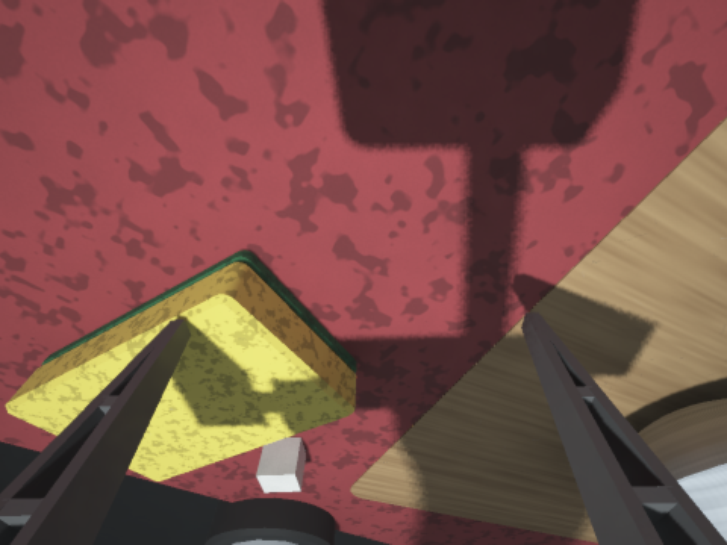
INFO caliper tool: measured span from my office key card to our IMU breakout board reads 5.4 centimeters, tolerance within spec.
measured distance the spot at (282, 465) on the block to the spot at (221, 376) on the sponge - 9.1 centimeters
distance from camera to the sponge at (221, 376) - 13.4 centimeters
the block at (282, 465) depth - 19.7 centimeters
